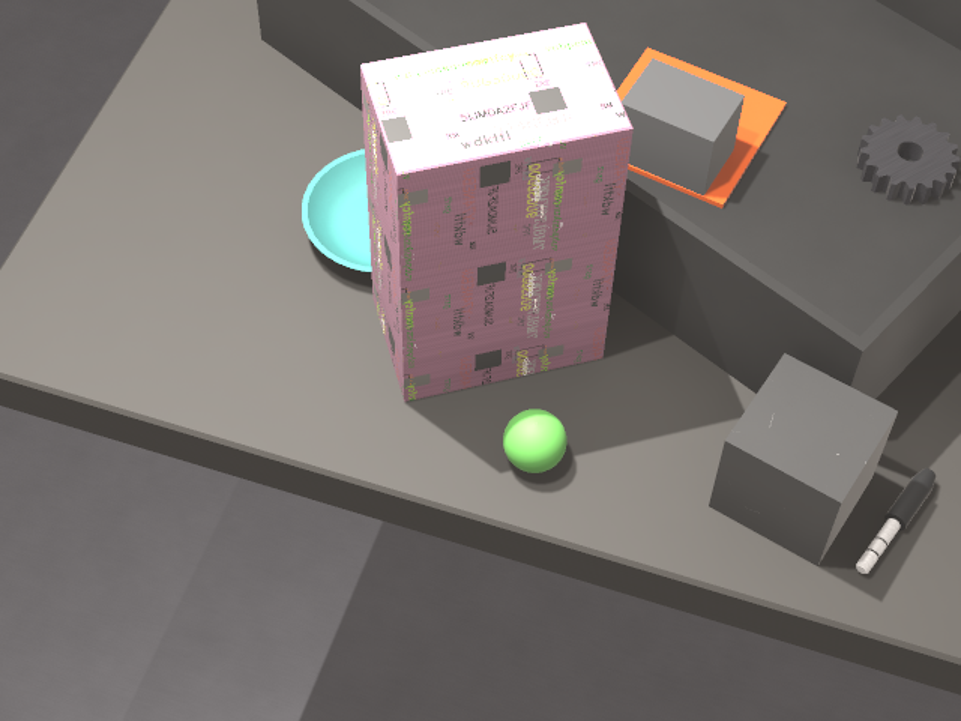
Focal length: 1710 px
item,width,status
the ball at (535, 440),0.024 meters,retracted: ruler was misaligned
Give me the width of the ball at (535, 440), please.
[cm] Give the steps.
Depth ≈ 75.6 cm
Opposite edges: (503, 440), (565, 440)
Apparent size = 565 - 503 = 62 px
Physical size = depth * apparent size / focal length = 75.6 * 62 / 1710 = 2.7 cm
